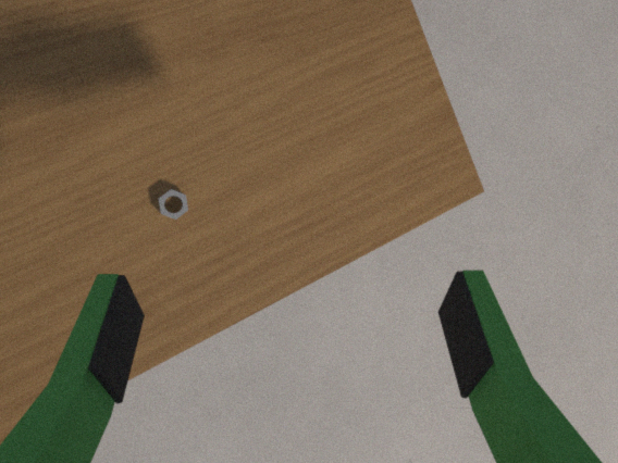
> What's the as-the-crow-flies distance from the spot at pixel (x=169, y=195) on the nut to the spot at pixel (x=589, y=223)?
271 mm
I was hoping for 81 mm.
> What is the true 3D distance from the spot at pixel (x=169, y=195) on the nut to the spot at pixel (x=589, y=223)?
271 mm
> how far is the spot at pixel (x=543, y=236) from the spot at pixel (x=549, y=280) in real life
30 mm
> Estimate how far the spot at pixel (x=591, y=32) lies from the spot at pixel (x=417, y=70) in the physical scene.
139 mm
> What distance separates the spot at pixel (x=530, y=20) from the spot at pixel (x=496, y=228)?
136 mm
